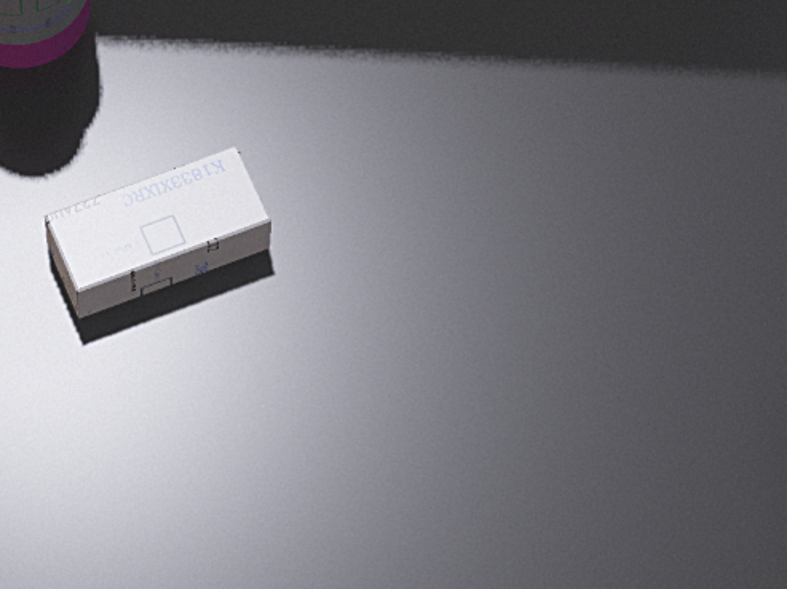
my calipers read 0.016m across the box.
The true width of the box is 0.016m.
